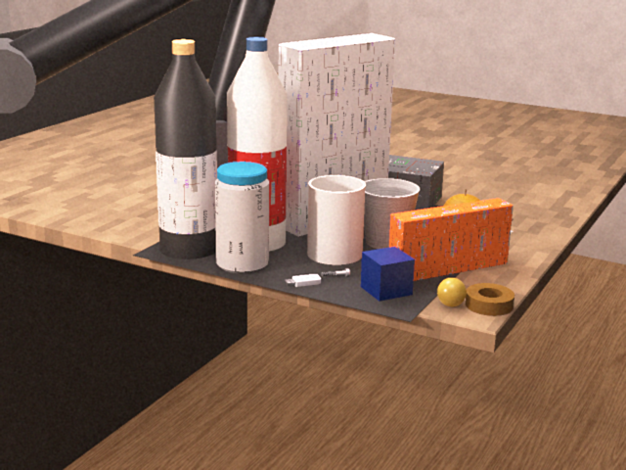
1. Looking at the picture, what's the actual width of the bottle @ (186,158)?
Approx. 0.09 m.
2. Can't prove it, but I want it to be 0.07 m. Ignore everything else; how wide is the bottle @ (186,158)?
Approx. 0.09 m.
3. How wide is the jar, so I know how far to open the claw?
Approx. 0.07 m.
